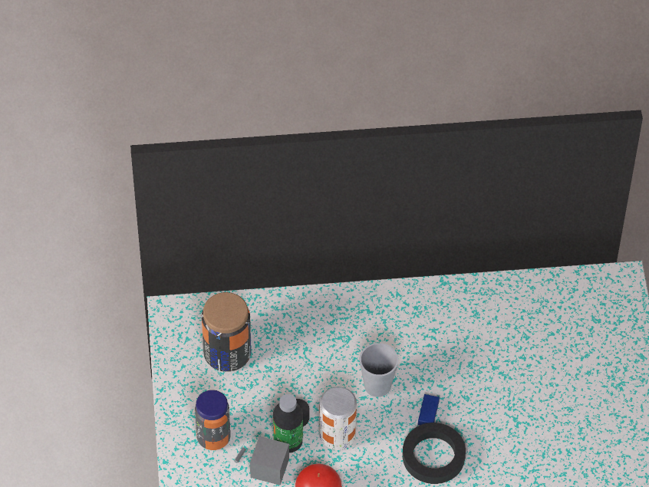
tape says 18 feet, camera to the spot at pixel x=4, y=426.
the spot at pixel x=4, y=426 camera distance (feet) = 18
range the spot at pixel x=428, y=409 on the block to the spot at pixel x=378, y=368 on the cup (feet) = 0.4
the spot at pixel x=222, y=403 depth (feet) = 15.3
